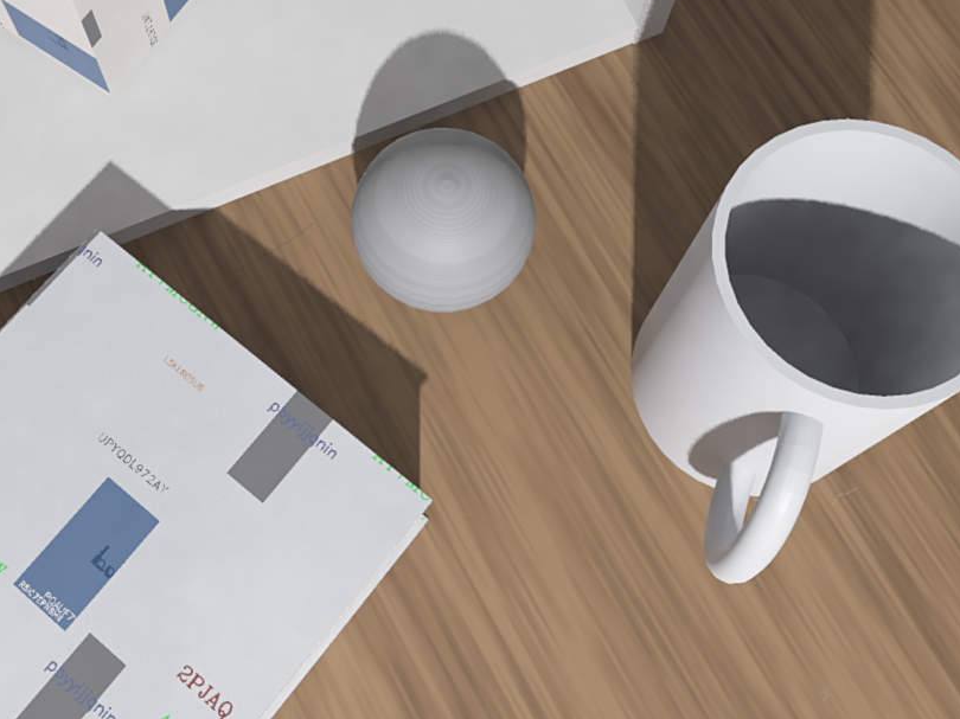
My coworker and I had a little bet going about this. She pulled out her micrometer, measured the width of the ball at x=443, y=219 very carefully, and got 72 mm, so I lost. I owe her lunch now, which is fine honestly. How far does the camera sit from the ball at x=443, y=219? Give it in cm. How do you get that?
Real size: about 7.2 cm (as stated)
Opposite edges: (351, 220), (535, 220)
Size in pixels = 535 - 351 = 184 px
Focal length: about 1370 px
Depth = focal length * real size / size in pixels = 1370 * 7.2 / 184 = 53.6 cm
